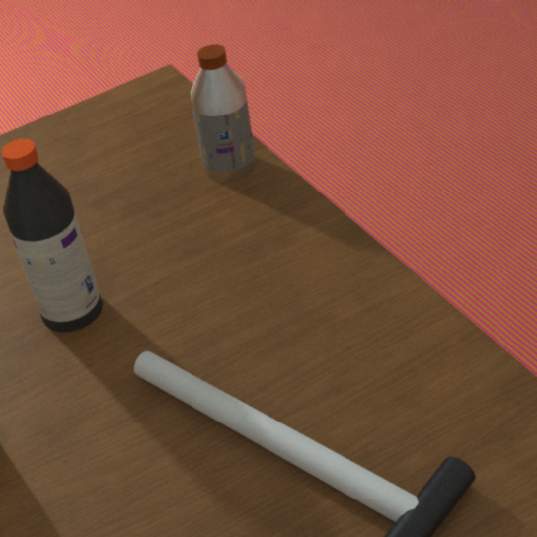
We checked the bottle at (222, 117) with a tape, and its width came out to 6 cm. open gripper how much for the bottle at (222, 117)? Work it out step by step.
Real span = 6.0 cm, as given
Answer: 6.0 cm
